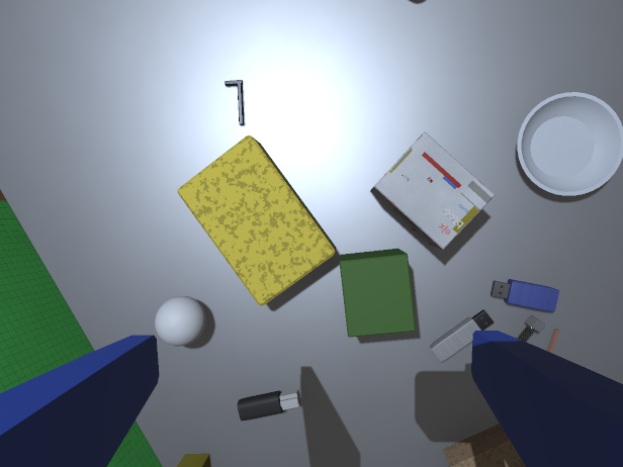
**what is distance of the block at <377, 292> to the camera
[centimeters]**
27.5cm

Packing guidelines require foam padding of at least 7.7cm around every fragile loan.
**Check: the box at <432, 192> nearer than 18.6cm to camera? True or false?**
False

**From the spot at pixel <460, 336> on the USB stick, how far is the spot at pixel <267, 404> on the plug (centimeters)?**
16.6cm

